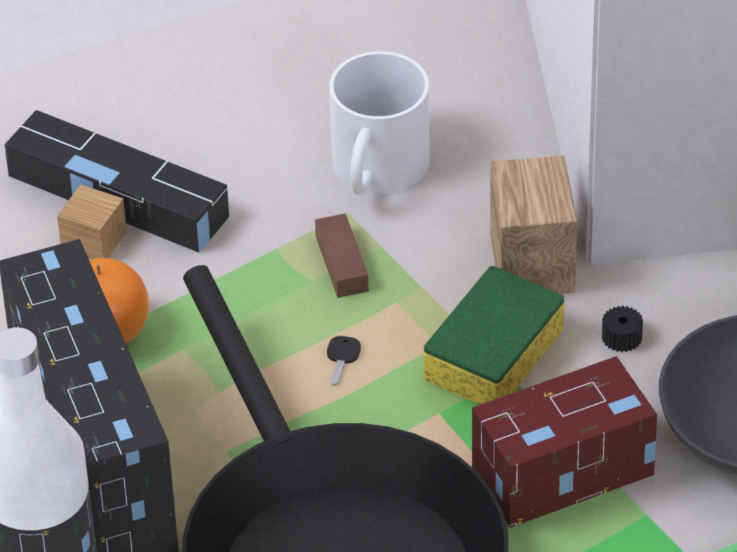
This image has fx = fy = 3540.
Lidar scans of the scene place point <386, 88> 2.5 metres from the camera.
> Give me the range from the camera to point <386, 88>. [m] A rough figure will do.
2.5 metres.
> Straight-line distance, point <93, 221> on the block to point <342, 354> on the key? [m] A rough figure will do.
Approx. 0.2 metres.
